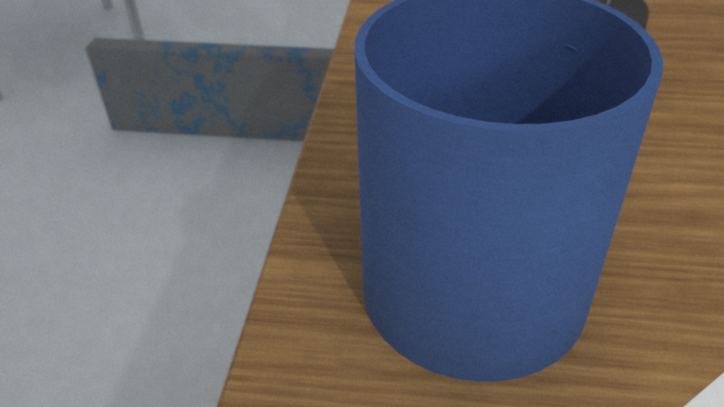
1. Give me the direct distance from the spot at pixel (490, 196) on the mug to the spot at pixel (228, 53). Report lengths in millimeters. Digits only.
1329
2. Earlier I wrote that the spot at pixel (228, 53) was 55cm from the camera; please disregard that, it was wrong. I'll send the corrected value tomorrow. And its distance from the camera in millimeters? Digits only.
1429
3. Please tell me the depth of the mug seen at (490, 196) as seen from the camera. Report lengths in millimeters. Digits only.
177
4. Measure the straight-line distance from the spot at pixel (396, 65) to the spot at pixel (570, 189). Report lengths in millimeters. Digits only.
81
